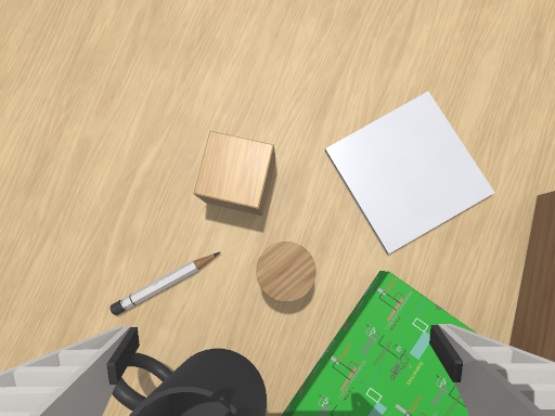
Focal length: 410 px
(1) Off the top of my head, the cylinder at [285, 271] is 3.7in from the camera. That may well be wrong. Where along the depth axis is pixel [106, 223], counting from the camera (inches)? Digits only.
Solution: 14.1
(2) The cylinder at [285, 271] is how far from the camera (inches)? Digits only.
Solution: 12
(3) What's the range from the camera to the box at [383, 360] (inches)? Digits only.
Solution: 11.9
